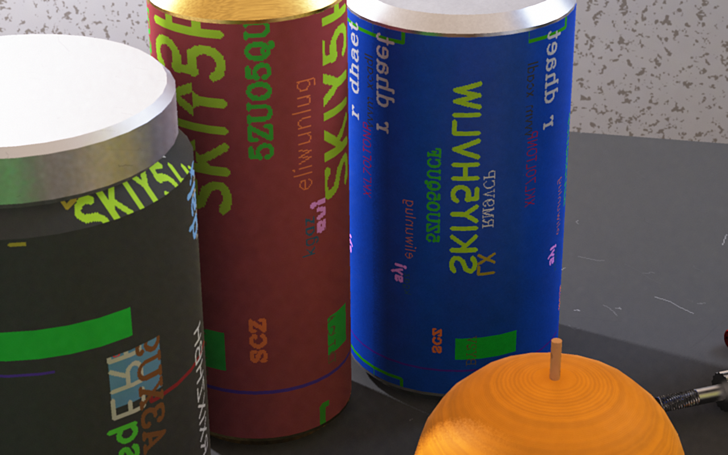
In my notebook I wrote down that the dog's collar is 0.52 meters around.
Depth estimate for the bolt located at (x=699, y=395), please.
around 0.472 meters

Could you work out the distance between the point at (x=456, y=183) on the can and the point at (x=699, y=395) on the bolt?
around 0.098 meters

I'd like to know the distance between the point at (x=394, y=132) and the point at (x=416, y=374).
around 0.077 meters

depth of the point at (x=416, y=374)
around 0.478 meters

